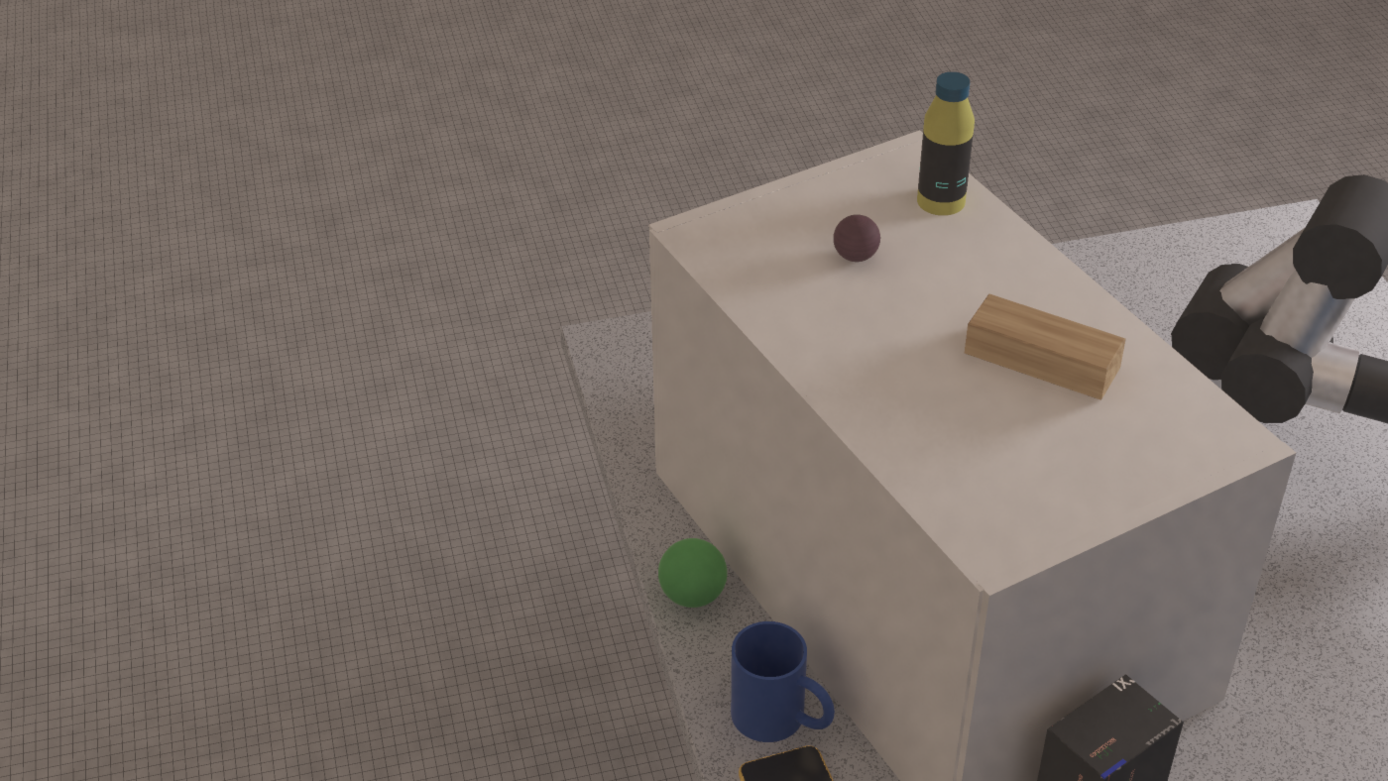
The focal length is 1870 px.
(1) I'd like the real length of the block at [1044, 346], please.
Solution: 13 centimetres
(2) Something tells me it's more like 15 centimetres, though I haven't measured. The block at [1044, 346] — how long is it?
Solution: 13 centimetres
